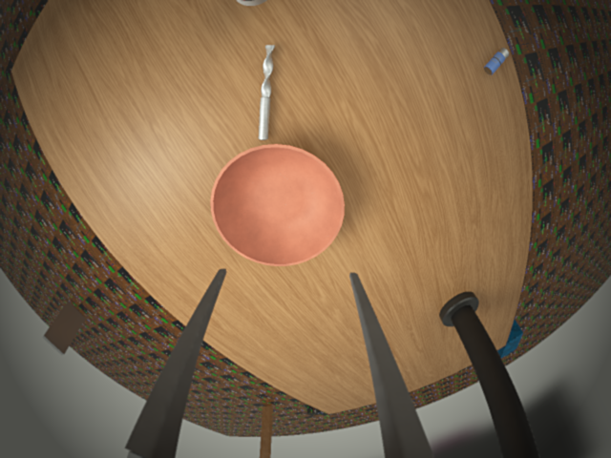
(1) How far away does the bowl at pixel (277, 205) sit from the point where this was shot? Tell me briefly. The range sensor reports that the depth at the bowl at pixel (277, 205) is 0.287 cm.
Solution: 0.287 cm can't be right. It looks like about 0.287 m.
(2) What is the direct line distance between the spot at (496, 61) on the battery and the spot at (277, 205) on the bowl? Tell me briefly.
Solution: About 0.344 m.
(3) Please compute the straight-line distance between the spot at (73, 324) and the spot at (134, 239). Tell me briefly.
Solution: Somewhere around 2.467 m.
